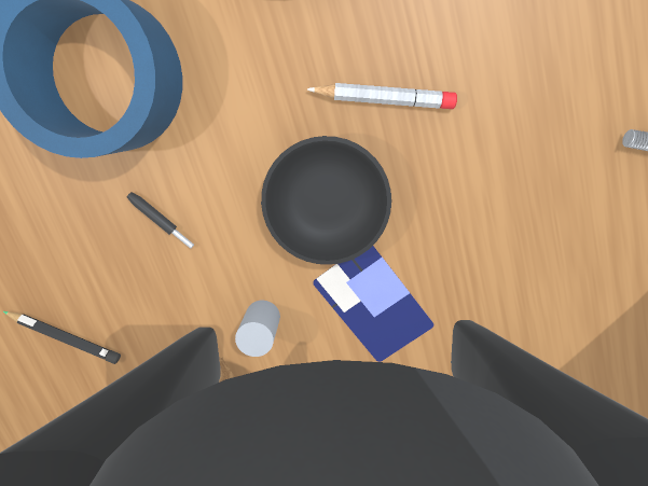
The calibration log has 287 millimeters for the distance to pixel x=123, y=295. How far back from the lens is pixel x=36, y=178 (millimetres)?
That's 268 millimeters.

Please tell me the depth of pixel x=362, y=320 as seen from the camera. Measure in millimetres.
286 millimeters from the camera.

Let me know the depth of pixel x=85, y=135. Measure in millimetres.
237 millimeters.

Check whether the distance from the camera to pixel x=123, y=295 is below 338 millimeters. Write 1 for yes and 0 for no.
1

